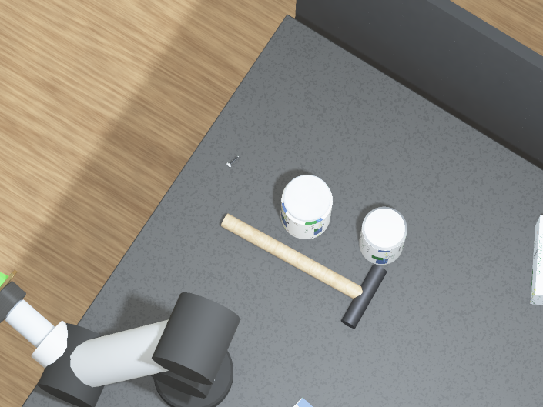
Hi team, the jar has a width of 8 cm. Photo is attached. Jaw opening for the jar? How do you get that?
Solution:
Actual size = 8.0 cm (given)
There's nothing to calculate: the width is 8.0 cm.
